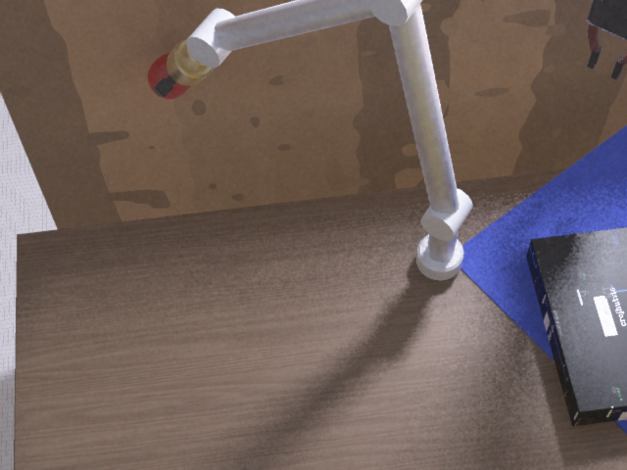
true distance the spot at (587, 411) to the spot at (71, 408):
0.8 meters
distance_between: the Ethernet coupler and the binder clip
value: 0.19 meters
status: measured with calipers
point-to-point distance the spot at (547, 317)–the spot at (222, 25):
0.7 meters
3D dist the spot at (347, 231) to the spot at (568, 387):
0.4 meters
